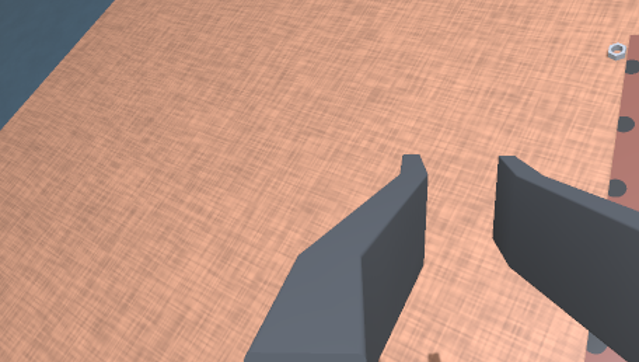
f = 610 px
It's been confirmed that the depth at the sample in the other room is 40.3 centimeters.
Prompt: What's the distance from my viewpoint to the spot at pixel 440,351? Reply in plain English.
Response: It's about 32.2 centimeters away.

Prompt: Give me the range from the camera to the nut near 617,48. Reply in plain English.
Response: Depth: 36.9 centimeters.

